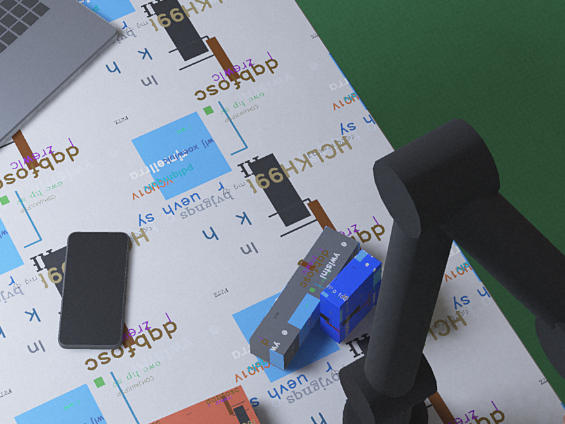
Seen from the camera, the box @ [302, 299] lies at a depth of 2.04 m.
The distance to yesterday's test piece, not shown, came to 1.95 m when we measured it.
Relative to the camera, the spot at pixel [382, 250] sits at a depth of 2.11 m.
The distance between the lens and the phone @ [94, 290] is 2.08 m.
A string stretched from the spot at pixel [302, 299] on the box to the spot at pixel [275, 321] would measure 0.04 m.
